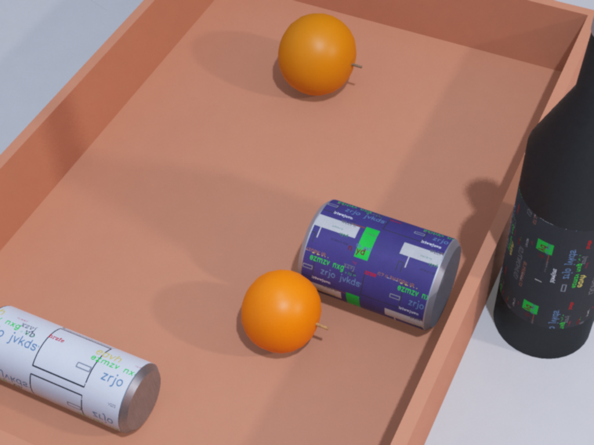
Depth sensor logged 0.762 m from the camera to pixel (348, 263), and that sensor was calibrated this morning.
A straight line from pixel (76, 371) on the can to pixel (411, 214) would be 0.319 m long.
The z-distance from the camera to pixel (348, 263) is 0.762 m.
